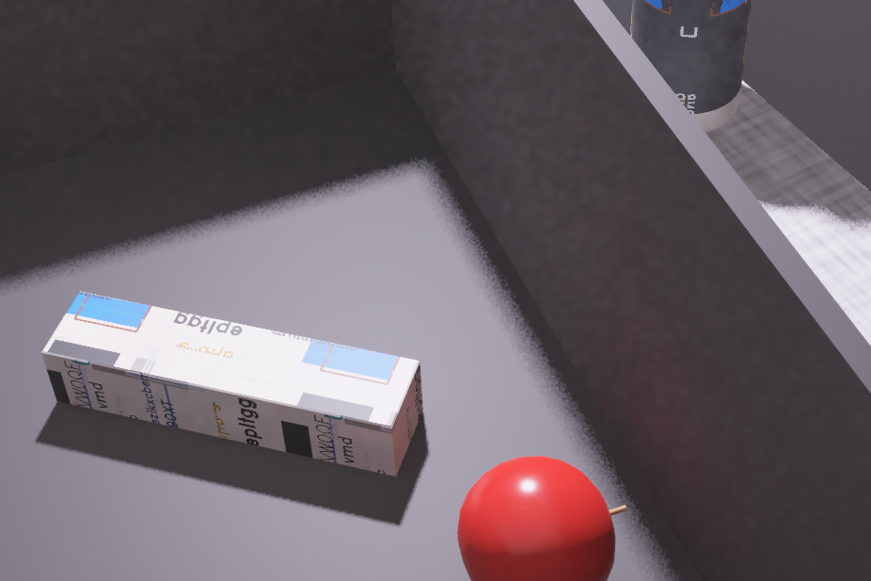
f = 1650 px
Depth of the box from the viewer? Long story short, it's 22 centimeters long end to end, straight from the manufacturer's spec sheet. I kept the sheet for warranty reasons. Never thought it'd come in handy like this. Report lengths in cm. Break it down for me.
Real size ≈ 22.0 cm (from the question)
Opposite edges: (50, 339), (417, 420)
Size in the image = sqrt((417 - 50)^2 + (420 - 339)^2) = 376 px
Distance = focal length * real size / size in the image = 1650 * 22.0 / 376 = 96.5 cm
